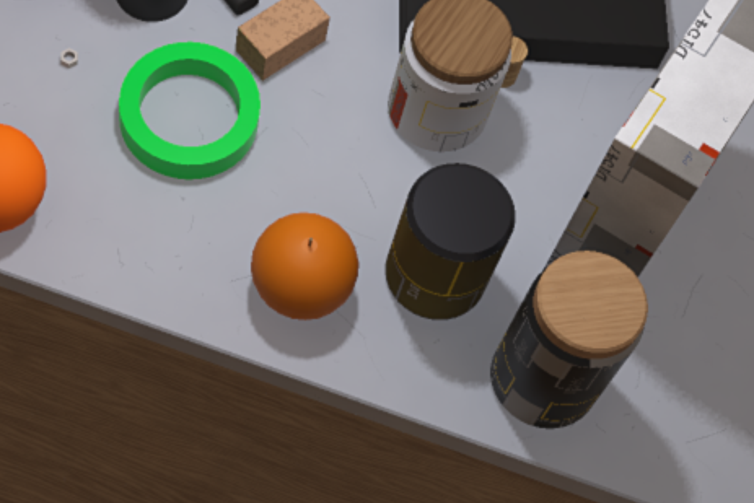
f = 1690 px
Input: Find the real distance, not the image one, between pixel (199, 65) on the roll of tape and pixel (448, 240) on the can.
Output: ~26.6 centimeters
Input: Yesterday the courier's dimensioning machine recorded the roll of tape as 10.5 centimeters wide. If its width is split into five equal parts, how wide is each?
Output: 2.1 centimeters
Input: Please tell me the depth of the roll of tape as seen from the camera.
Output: ~129.7 centimeters
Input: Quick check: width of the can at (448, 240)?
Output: ~7 centimeters
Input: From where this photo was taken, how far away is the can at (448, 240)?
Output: ~113 centimeters
